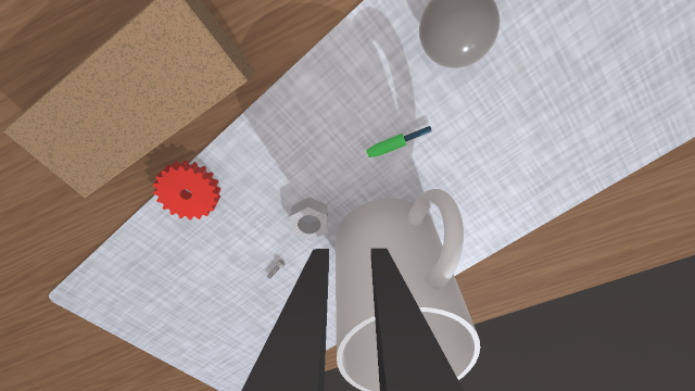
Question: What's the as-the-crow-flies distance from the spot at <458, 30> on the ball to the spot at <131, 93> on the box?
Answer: about 17.2 centimetres

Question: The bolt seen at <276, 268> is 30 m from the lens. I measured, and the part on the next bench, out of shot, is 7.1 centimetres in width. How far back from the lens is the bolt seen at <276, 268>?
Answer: That 30 m doesn't fit this picture. I'd estimate 29.6 centimetres.

